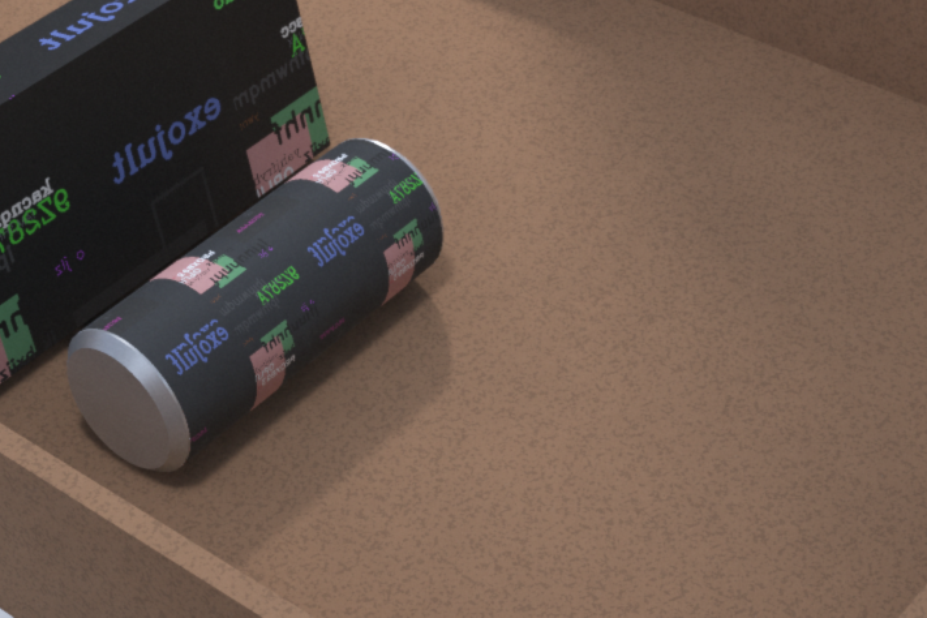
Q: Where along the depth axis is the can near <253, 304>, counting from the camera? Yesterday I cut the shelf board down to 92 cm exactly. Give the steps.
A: Real size ≈ 5.2 cm
Edges: (207, 239), (307, 364)
Size in pixels = √((307 - 207)² + (364 - 239)²) = 160 px
Focal length ≈ 2210 px
Distance from the camera = focal length · real size / size in pixels = 2210 · 5.2 / 160 = 71.8 cm
